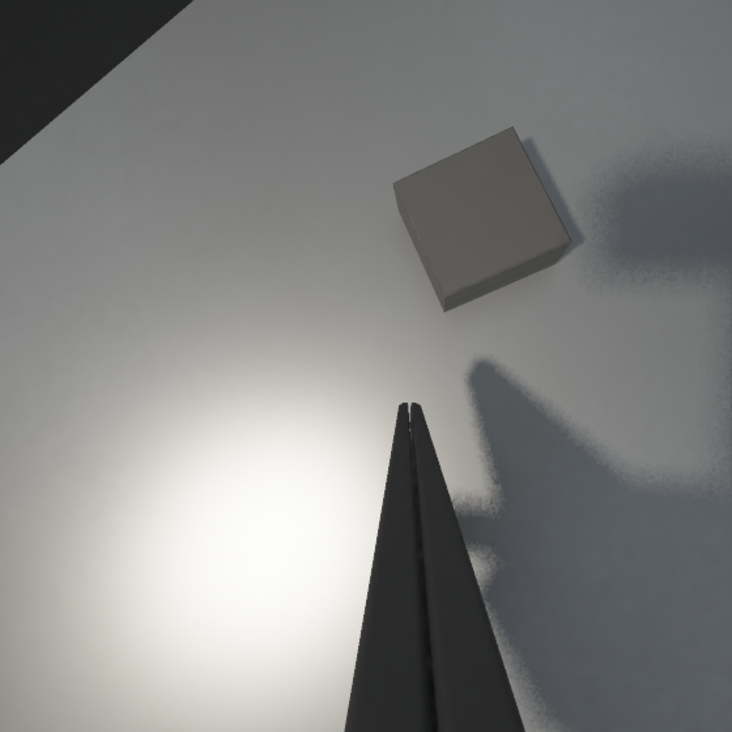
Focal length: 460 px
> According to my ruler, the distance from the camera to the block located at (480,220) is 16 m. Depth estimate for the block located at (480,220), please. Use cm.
That 16 m doesn't fit this picture. I'd estimate 16.4 centimeters.
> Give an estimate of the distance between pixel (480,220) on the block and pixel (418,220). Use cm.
2.2 centimeters.
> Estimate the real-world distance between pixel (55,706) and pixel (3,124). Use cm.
147.9 centimeters.
